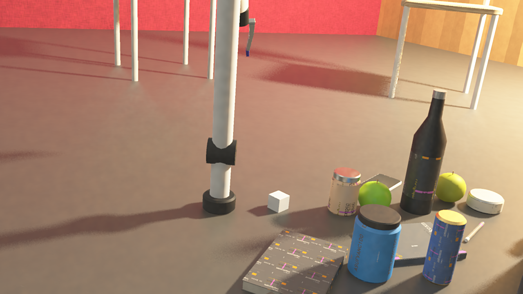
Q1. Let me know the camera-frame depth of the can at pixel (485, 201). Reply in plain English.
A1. The camera is 117.3 cm from the can at pixel (485, 201).

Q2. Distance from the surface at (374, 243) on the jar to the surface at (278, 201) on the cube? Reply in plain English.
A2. I'd say 30.4 cm.

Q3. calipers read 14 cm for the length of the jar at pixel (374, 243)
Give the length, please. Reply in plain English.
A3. It's 14 cm.

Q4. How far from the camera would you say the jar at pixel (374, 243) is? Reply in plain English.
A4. That's 82.6 cm.

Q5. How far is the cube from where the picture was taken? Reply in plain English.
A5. Depth: 107.7 cm.

